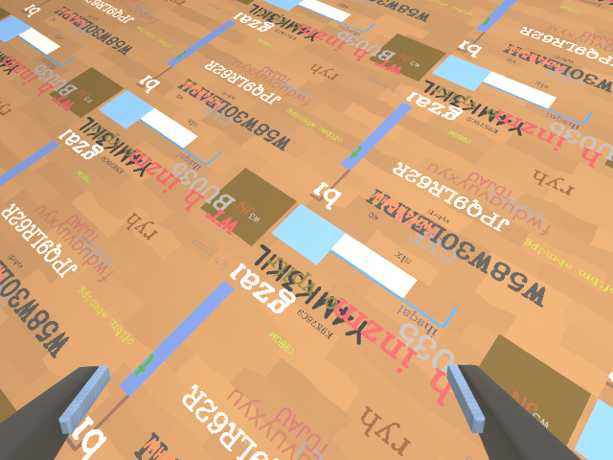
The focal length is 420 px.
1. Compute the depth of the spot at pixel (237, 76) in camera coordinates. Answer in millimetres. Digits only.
346
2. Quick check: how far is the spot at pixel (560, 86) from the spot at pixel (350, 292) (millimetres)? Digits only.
231
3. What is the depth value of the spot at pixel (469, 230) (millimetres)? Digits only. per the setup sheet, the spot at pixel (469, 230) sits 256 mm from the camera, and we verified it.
256
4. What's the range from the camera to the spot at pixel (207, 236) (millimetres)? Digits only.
266
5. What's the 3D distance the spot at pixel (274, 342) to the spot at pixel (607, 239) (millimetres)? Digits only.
202
